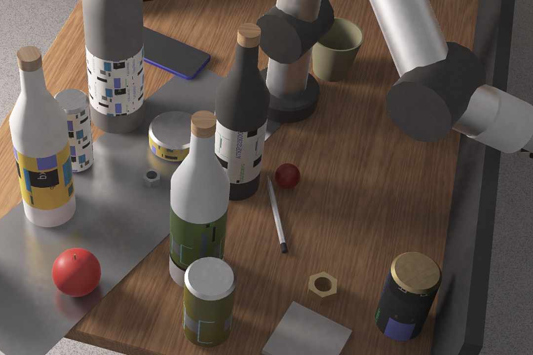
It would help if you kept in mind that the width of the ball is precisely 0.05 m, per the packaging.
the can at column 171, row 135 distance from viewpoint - 1.8 m.
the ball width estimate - 0.05 m.
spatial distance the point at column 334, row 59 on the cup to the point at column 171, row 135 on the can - 0.41 m.
